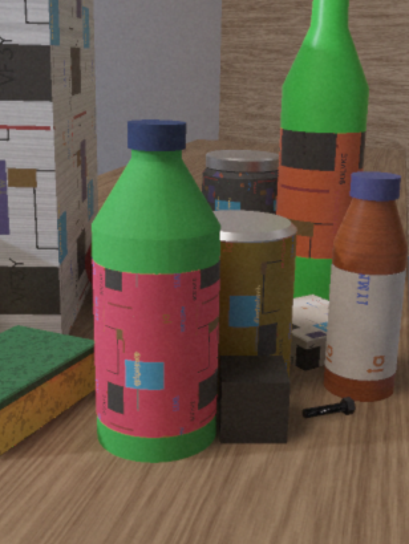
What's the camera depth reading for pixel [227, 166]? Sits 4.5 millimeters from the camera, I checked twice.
It looks closer to 742 millimeters, so I'd double-check that 4.5 millimeters.

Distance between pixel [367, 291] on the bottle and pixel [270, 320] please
Approx. 62 millimeters

